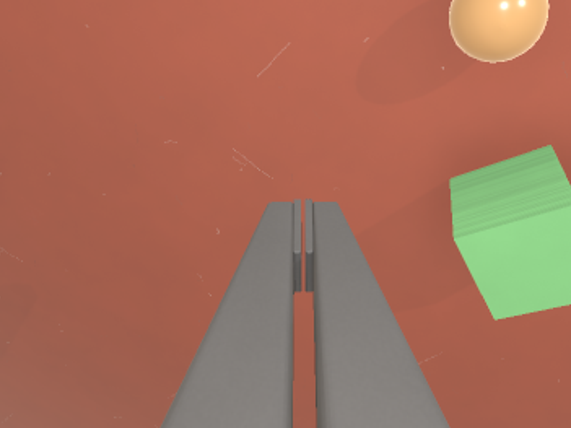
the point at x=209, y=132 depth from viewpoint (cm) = 30.8
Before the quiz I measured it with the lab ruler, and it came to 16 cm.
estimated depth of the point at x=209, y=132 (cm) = 16
